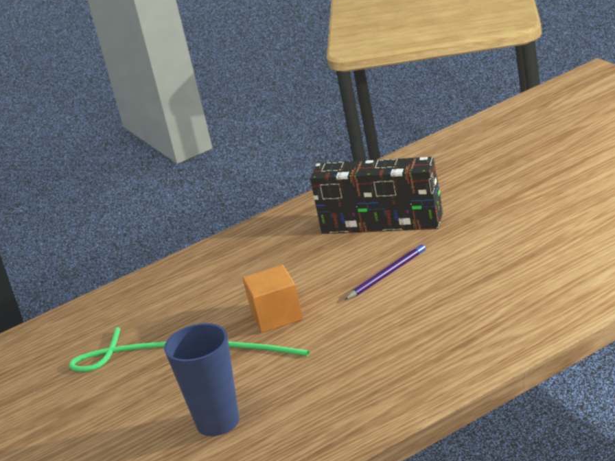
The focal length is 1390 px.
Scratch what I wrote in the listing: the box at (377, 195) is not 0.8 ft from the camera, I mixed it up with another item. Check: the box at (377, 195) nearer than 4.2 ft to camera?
no
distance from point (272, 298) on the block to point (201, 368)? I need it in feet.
0.7 ft
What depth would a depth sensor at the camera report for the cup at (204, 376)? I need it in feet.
4.9 ft
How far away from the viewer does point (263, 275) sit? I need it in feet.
5.6 ft
